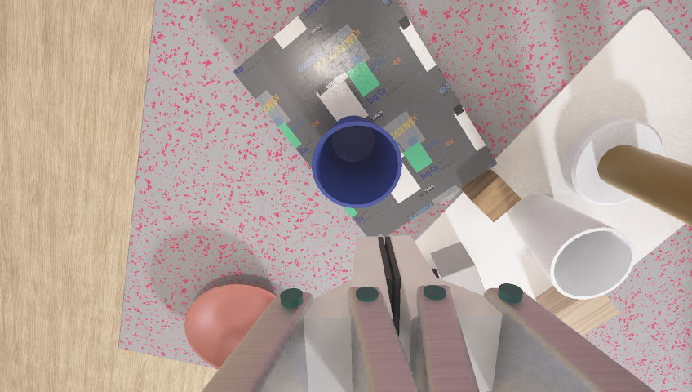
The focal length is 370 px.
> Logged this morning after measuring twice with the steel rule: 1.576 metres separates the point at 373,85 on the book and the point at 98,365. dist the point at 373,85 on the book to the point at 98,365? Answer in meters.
1.576 metres
